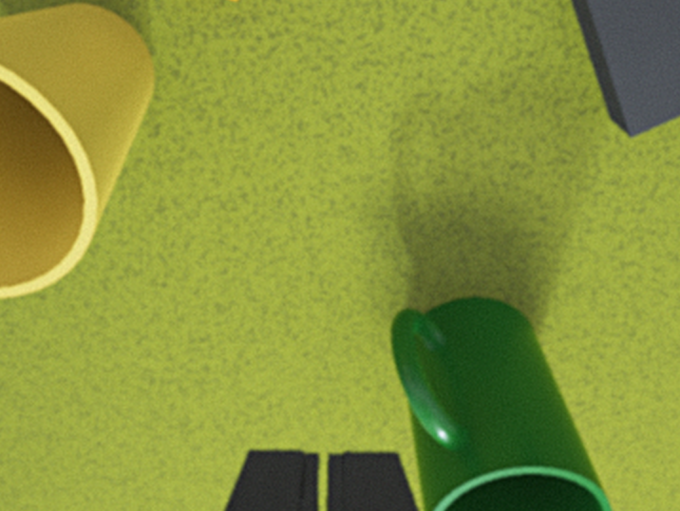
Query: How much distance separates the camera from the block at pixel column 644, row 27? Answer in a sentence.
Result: It's 8.8 inches away.
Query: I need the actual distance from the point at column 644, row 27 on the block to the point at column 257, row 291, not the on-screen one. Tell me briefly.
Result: 7.9 inches
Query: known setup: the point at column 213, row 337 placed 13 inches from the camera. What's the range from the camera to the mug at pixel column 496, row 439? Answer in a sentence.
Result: That's 9.6 inches.
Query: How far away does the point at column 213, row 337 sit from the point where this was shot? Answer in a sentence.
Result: The depth is 13 inches.
